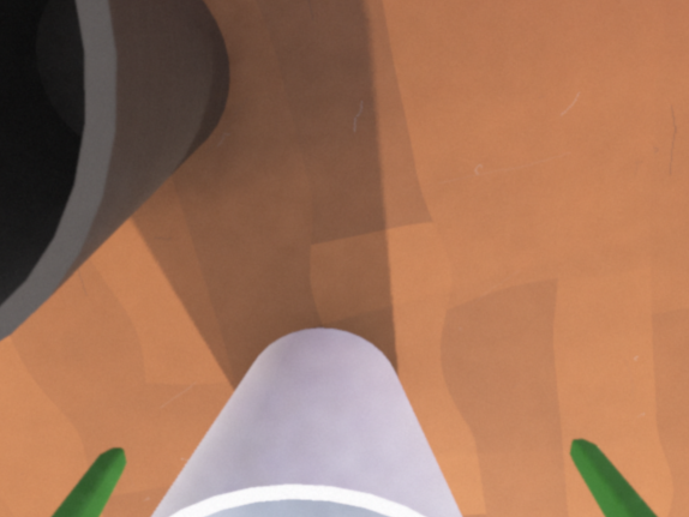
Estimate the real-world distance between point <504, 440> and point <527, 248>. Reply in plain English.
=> They're about 7.6 centimeters apart.
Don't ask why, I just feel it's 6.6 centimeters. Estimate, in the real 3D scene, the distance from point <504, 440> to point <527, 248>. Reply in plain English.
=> Straight line: 7.6 centimeters.
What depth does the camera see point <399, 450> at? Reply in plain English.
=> The camera is 10.7 centimeters from point <399, 450>.
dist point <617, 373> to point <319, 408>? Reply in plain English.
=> The distance is about 12.1 centimeters.
